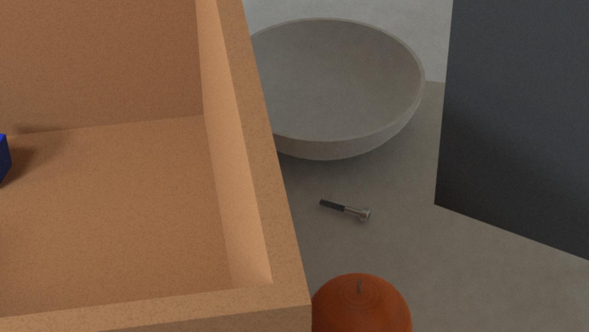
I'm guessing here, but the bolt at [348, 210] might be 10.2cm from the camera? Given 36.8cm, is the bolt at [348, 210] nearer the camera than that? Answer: no
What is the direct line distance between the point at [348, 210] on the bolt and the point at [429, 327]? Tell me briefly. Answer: Around 10.7cm.
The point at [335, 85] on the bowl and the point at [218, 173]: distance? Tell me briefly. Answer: Straight line: 17cm.
